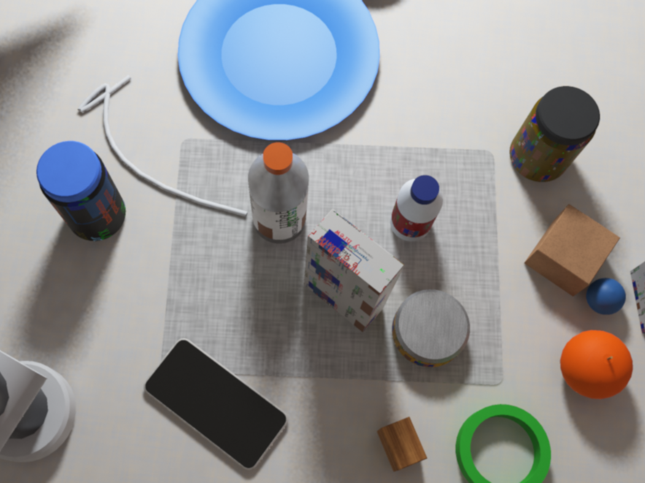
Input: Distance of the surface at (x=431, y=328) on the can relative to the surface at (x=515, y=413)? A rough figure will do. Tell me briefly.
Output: It's about 0.13m.
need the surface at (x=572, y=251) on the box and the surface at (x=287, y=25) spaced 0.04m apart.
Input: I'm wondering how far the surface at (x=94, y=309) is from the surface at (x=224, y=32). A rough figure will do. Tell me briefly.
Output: Estimated: 0.4m.
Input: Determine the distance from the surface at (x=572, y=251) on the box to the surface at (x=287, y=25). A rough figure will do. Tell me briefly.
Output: approx 0.46m
